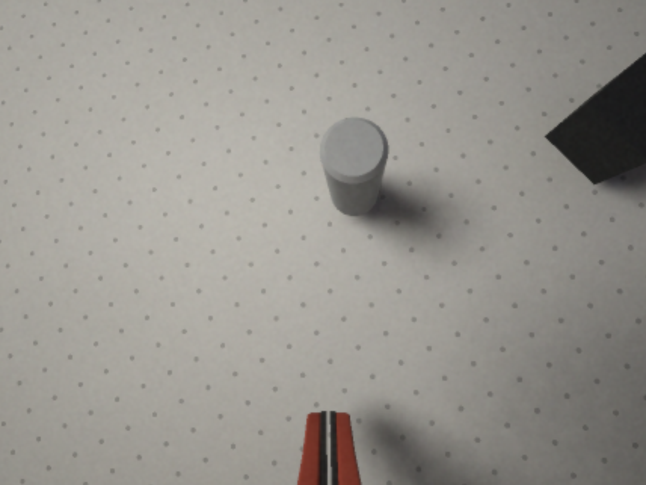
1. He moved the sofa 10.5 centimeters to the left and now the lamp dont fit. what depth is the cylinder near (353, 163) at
Its depth is about 8.9 centimeters.
